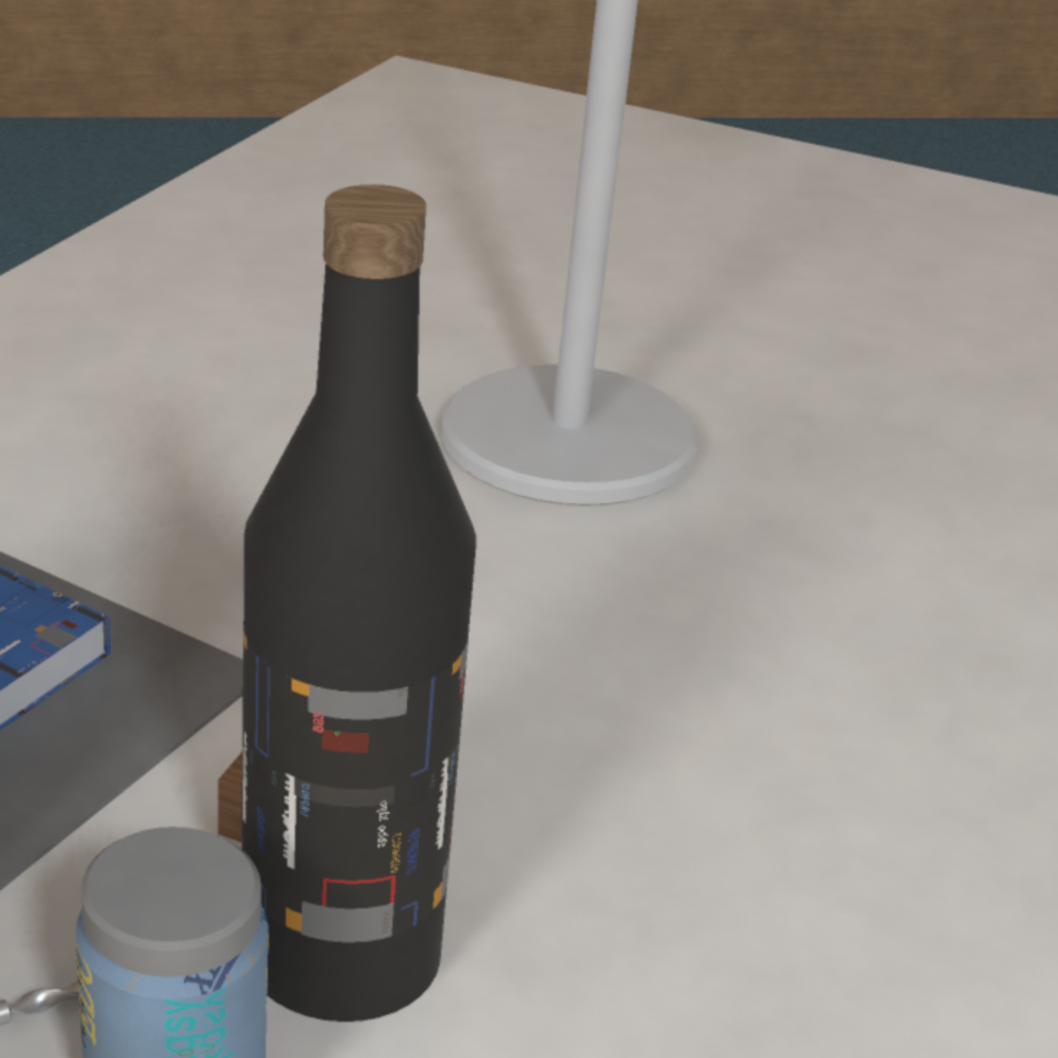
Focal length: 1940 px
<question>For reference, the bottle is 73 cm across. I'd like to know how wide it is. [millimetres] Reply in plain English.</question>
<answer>Roughly 73 millimeters. The 73 cm figure must have the wrong number or unit.</answer>
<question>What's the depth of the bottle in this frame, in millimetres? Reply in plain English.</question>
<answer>Somewhere near 613 millimeters.</answer>
